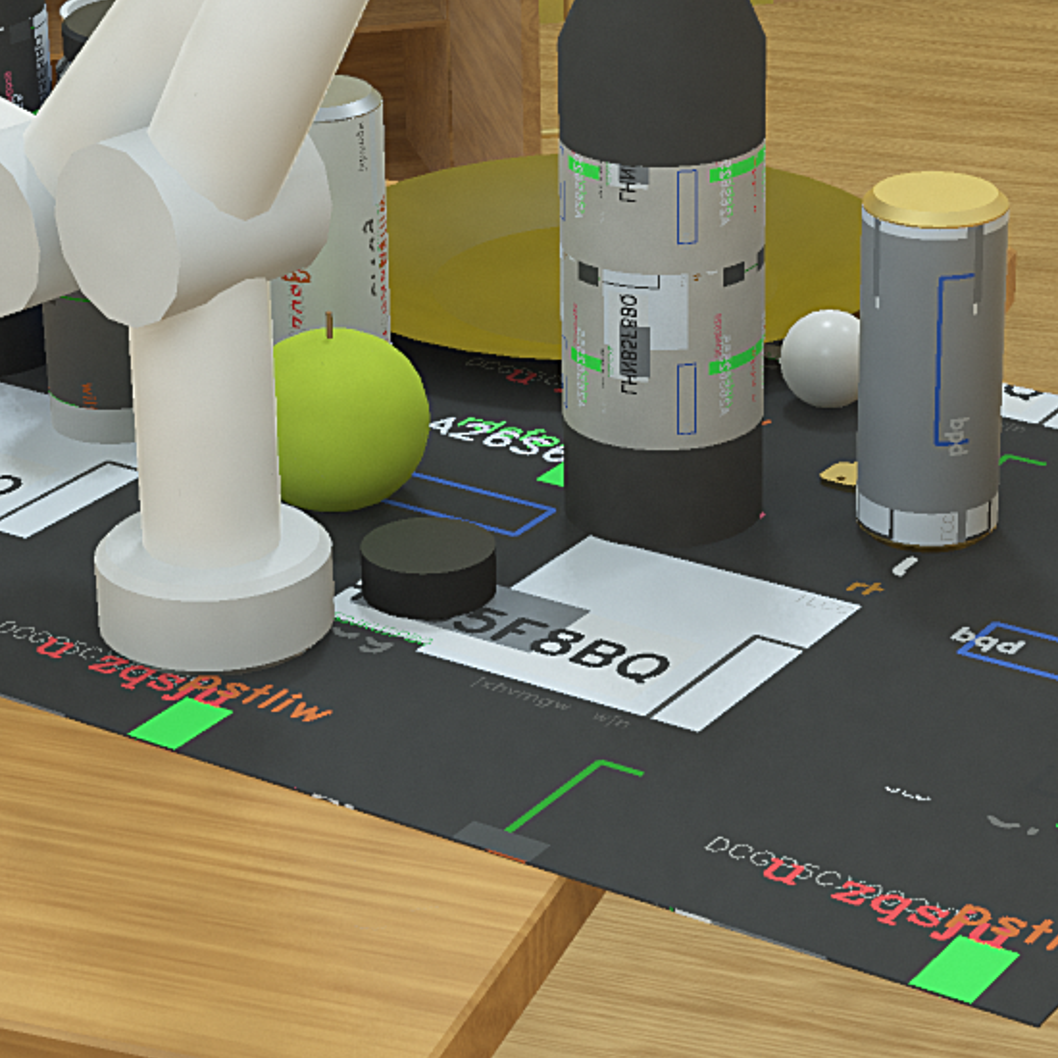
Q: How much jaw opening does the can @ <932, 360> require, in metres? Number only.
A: 0.05
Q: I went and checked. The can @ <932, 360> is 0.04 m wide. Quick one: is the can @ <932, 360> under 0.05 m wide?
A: Yes.
